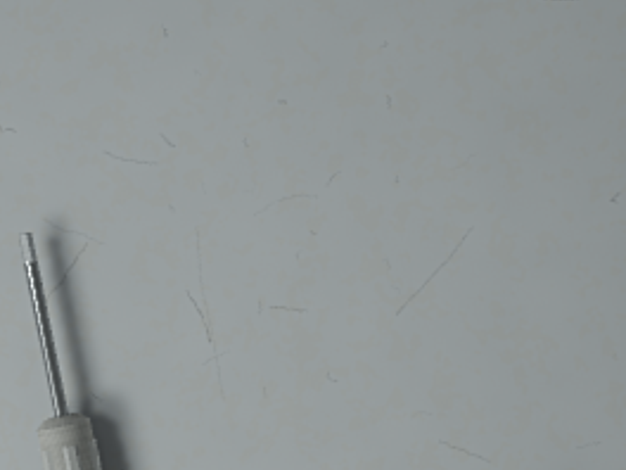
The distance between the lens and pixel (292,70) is 32.6 centimetres.
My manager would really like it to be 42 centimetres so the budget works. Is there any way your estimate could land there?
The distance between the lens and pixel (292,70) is 32.6 centimetres.
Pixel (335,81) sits 32.5 centimetres from the camera.
